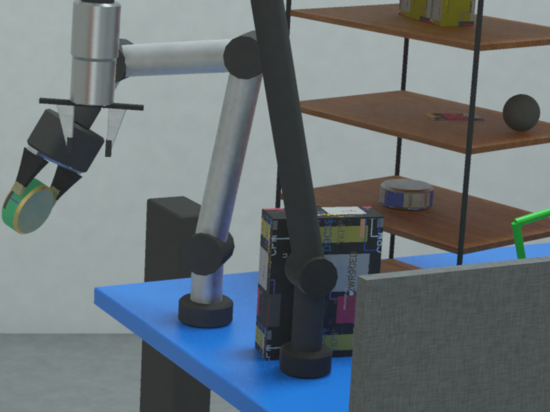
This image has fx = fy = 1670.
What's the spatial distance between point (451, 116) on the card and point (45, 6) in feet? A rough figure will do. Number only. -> 9
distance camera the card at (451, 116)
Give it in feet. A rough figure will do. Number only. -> 9
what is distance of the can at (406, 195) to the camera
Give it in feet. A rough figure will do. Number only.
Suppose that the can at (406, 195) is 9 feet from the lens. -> 9
